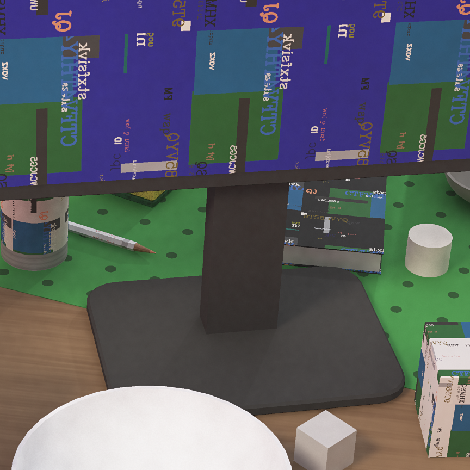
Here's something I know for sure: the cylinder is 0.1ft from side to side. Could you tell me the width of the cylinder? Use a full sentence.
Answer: The cylinder has a width of 0.1ft.
